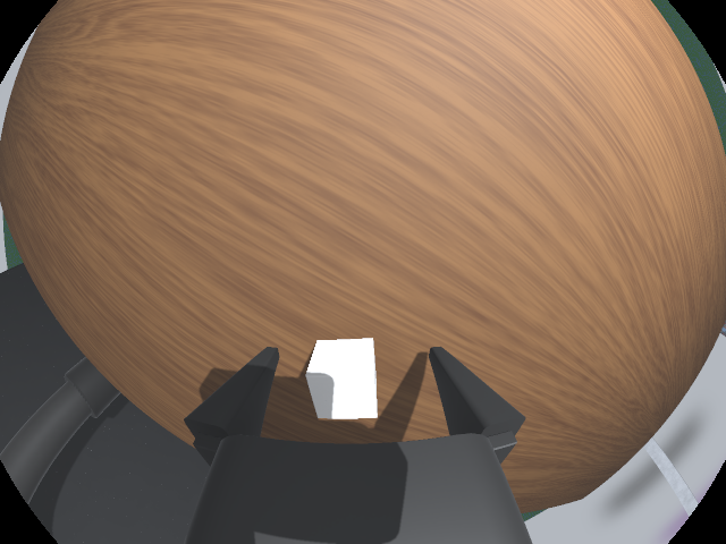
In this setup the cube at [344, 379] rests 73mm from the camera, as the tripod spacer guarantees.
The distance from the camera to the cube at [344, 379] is 73mm.
